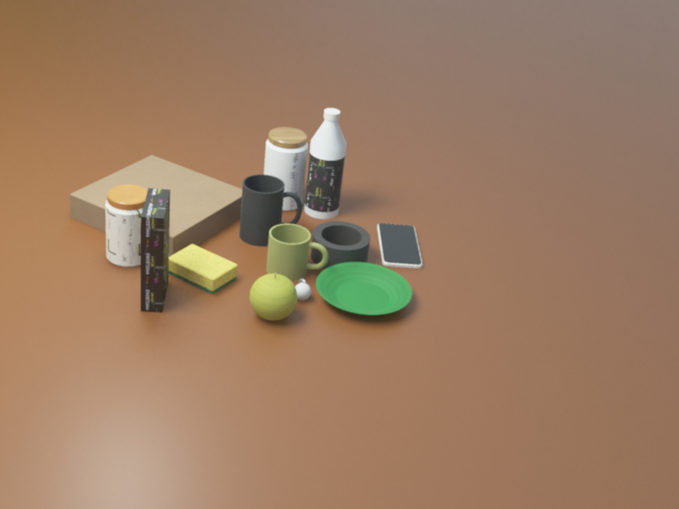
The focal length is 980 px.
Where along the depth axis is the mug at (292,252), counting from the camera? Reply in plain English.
Estimated at 1.71 m.
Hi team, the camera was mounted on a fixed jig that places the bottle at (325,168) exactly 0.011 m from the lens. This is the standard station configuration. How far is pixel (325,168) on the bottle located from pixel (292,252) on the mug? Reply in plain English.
That's roughly 0.25 m.
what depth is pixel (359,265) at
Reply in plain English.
1.77 m.
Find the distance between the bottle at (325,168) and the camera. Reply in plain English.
It looks closer to 1.89 m, so I'd double-check that 0.011 m.
